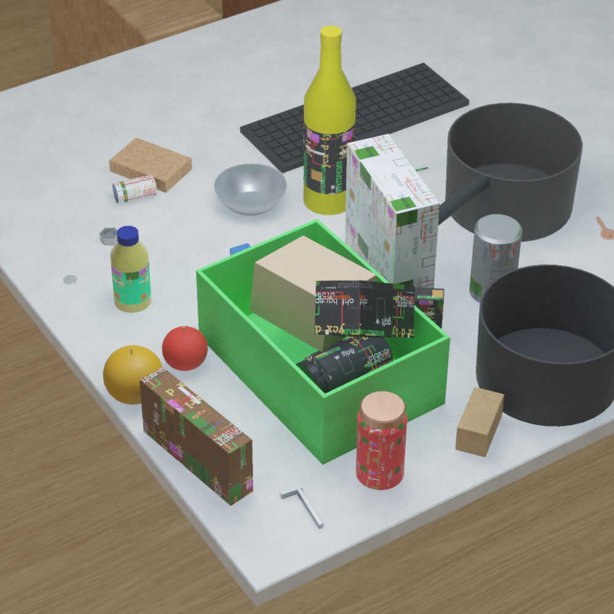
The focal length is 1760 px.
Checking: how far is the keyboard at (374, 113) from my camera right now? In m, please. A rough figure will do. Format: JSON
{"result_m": 2.8}

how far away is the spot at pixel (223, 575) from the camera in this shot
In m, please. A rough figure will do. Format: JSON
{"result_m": 3.1}

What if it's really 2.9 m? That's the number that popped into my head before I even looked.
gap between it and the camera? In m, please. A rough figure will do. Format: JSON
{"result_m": 3.1}

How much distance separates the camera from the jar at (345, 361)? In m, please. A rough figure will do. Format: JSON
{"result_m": 2.3}

